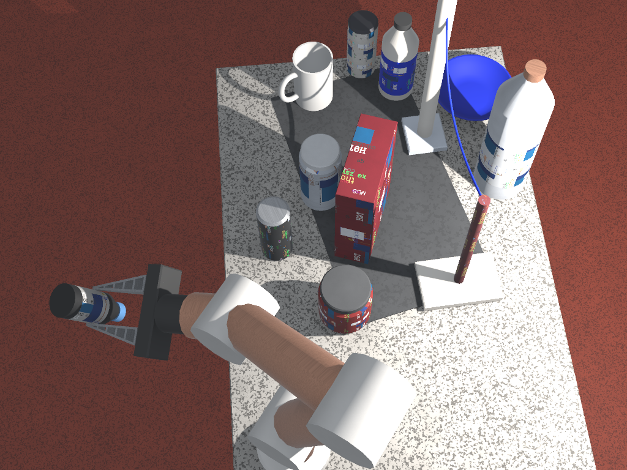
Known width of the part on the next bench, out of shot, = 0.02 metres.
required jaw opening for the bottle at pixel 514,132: 0.08 metres.
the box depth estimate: 1.3 metres.
